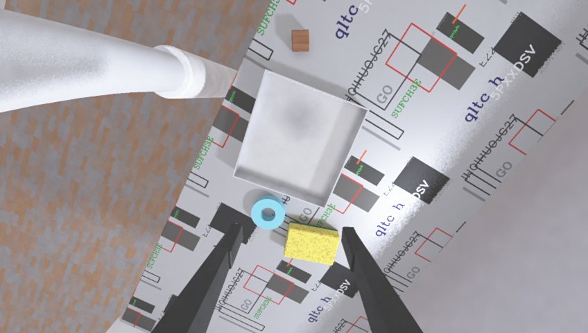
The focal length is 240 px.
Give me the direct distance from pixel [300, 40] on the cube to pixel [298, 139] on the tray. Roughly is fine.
approx 17 cm
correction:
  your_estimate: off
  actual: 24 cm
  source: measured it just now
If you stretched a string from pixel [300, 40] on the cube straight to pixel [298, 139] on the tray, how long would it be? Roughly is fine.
Straight line: 24 cm.
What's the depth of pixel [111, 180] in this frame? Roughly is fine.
The camera is 191 cm from pixel [111, 180].
